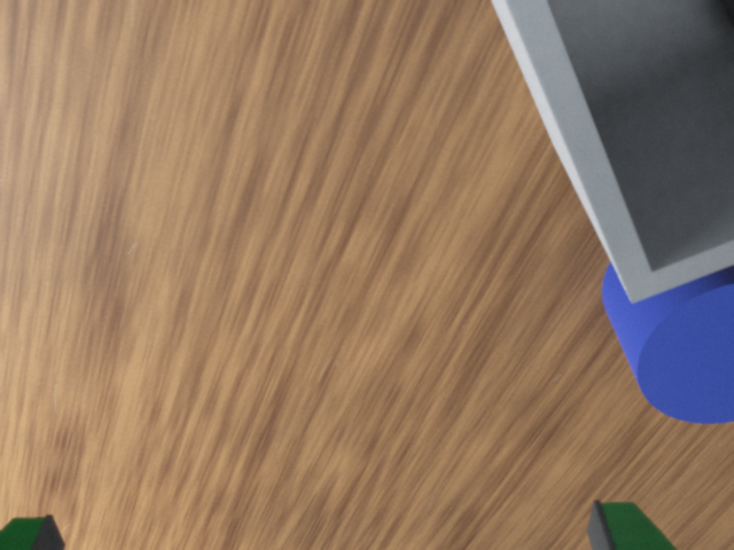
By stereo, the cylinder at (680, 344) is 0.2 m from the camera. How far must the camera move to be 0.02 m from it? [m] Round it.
0.18 m

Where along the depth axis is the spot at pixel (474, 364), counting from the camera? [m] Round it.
Approximately 0.26 m

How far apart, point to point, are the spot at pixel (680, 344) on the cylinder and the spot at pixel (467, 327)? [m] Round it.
Approximately 0.07 m

